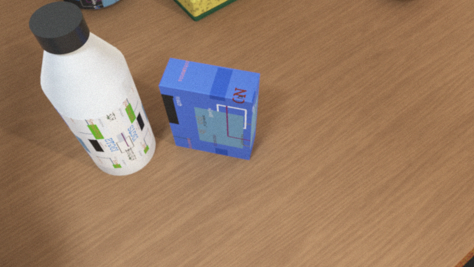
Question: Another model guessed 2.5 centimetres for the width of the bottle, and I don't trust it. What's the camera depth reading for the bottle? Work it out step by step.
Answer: Physical size ~ 5.6 cm
Edge pixels: (57, 111), (126, 62)
Apparent size = sqrt((126 - 57)**2 + (111 - 62)**2) = 85 px
Focal length ~ 380 px
Distance from the camera = focal length * physical size / apparent size = 380 * 5.6 / 85 = 25.0 cm
